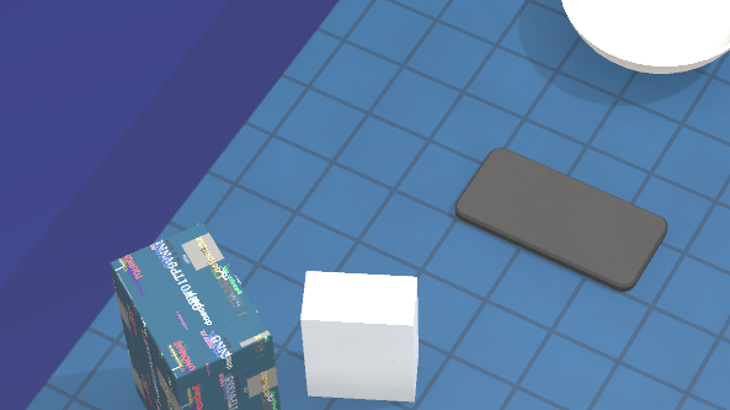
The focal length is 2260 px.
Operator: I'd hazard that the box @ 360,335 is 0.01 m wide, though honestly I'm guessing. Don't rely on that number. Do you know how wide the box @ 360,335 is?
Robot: 0.07 m
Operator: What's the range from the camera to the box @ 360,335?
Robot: 1.45 m
